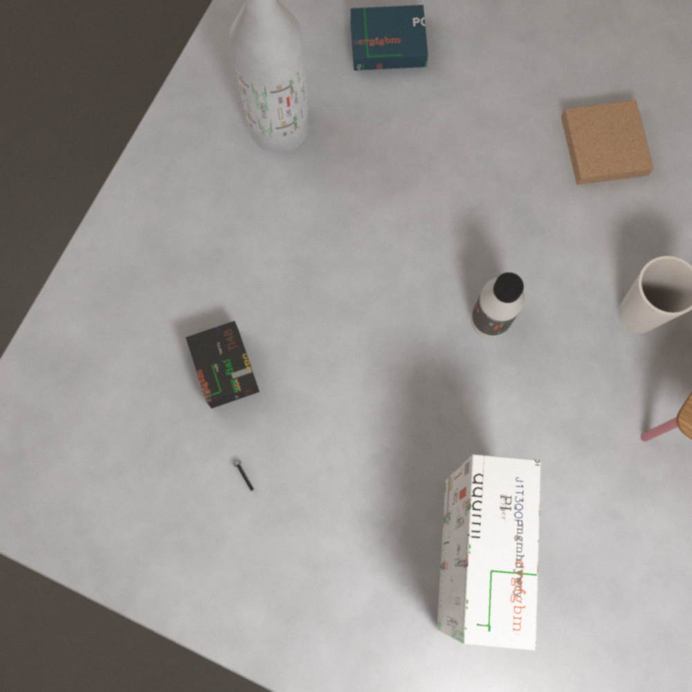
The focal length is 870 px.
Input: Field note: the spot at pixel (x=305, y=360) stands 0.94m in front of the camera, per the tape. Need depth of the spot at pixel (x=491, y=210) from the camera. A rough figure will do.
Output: 0.99m
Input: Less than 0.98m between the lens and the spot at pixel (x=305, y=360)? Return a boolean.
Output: True
